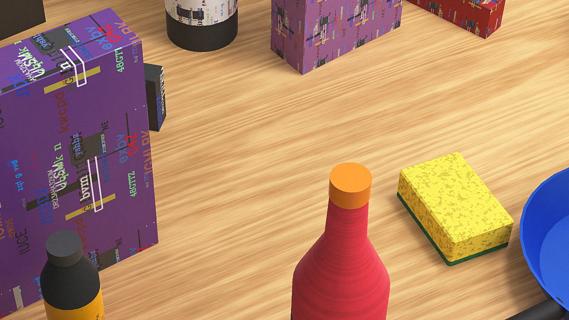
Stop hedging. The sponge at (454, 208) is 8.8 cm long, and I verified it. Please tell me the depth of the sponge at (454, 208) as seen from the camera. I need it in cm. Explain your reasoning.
Real size = 8.8 cm (given)
Edges: (422, 162), (487, 252)
Apparent size = √((487 - 422)² + (252 - 162)²) = 111 px
Focal length ≈ 1120 px
Distance from the camera = focal length · real size / apparent size = 1120 · 8.8 / 111 = 88.8 cm
